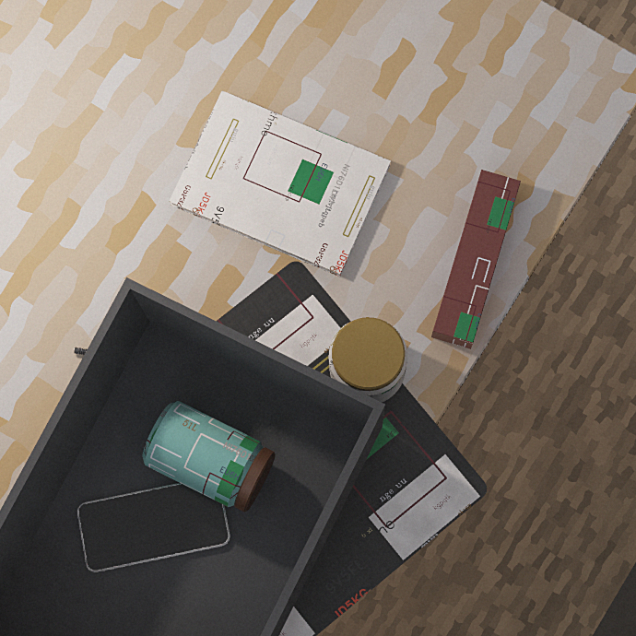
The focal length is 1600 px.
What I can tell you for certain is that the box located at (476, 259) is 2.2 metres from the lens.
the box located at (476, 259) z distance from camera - 2.2 metres
